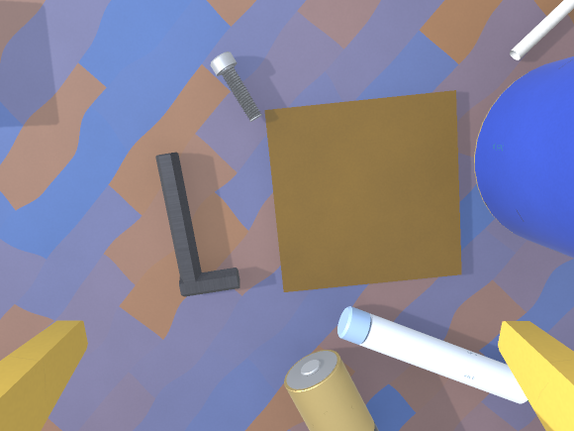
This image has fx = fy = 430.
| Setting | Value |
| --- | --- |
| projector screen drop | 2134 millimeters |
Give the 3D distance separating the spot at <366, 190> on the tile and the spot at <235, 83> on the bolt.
68 millimeters
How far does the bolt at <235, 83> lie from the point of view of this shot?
165 millimeters
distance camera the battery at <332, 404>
169 millimeters
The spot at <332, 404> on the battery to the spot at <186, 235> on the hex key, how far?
88 millimeters
